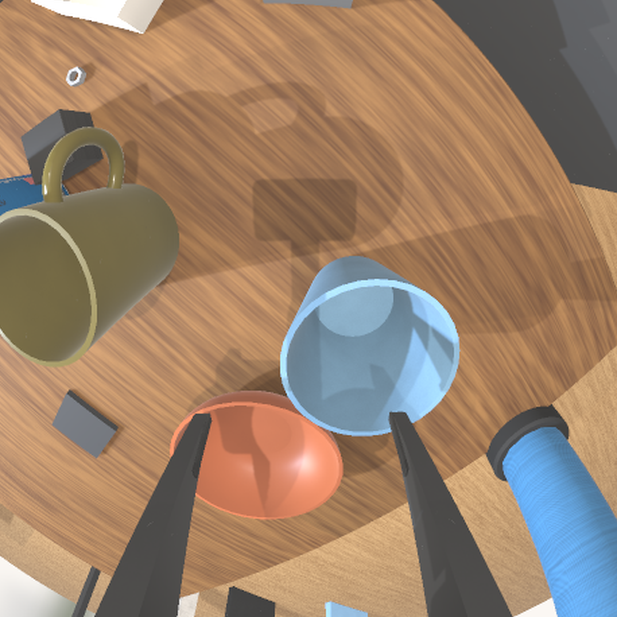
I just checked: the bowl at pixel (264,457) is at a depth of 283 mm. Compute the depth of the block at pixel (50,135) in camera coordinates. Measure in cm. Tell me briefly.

Depth: 15.6 cm.

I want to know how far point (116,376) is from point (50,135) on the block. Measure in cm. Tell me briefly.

18.7 cm

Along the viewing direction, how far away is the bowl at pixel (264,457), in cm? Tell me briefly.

Based on your figure, 28.3 cm.

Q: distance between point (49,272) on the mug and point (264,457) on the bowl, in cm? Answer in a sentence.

It comes to 21.7 cm.

